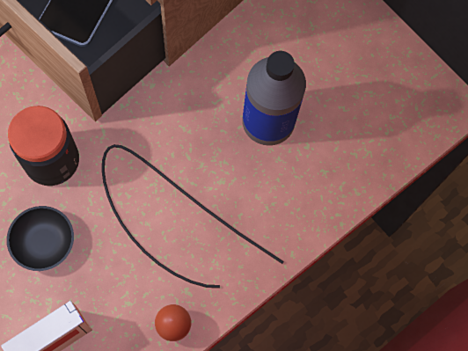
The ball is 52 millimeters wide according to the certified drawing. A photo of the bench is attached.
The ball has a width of 52 millimeters.
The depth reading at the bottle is 1107 millimeters.
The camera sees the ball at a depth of 1117 millimeters.
